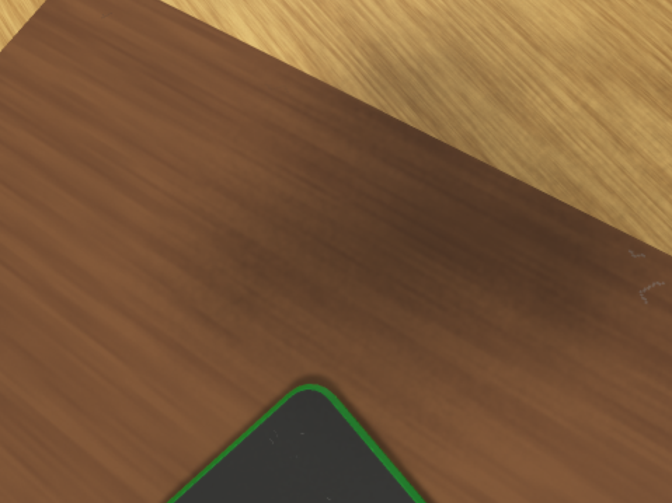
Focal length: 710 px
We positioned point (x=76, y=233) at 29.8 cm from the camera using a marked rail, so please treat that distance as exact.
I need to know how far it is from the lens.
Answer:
That's 29.8 cm.
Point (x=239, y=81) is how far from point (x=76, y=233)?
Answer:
It comes to 9.4 cm.
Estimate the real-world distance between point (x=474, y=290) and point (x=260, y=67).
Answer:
It comes to 13.7 cm.
